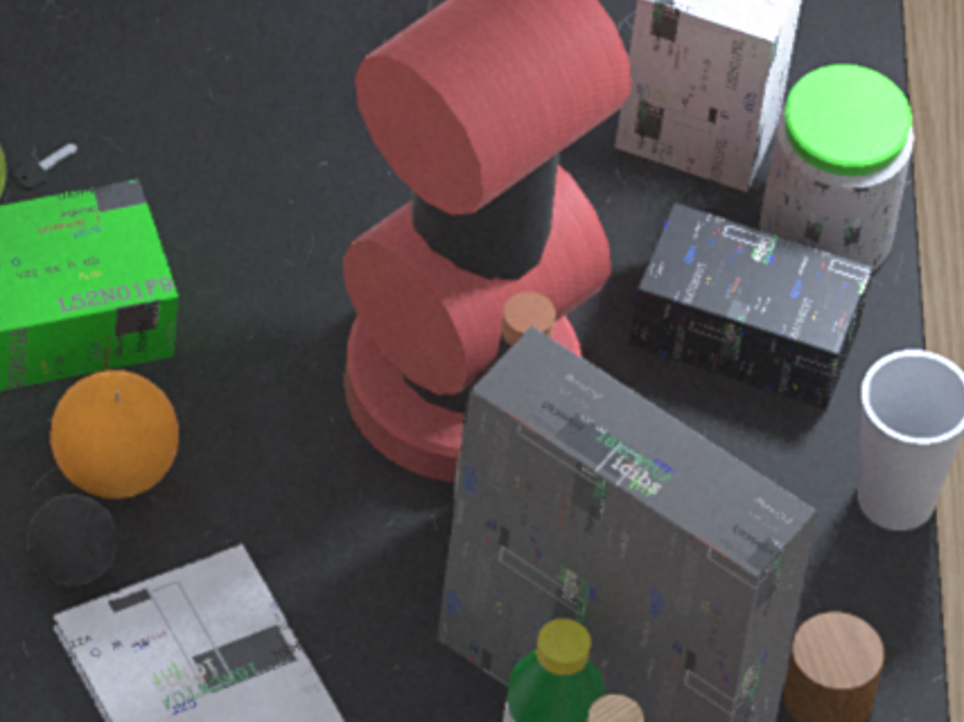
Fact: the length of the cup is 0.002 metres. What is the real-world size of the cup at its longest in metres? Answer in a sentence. About 0.11 metres, going by the photo. Is 0.002 metres a typo?
